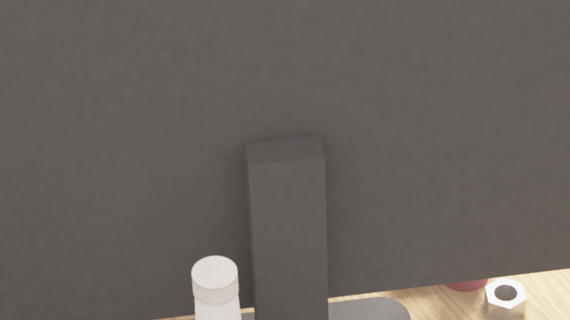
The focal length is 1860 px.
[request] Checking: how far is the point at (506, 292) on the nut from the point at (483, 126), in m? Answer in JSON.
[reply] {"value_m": 0.28}
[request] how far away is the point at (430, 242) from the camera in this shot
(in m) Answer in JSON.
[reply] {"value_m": 1.43}
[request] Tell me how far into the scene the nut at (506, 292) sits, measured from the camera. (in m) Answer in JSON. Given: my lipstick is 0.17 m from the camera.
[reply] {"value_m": 1.59}
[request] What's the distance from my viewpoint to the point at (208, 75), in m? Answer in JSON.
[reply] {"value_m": 1.29}
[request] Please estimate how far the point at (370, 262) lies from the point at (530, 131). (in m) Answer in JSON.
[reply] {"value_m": 0.17}
